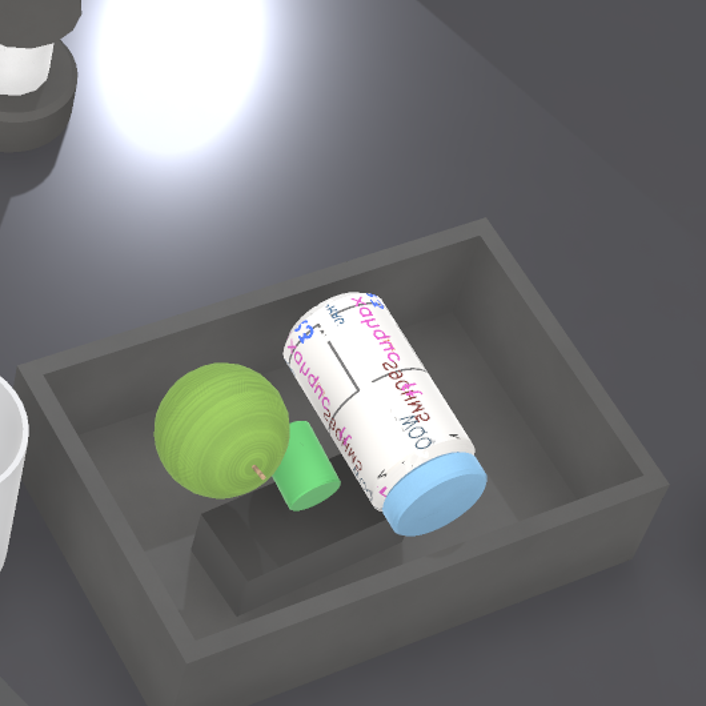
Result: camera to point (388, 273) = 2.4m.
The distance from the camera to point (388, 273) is 2.4m.
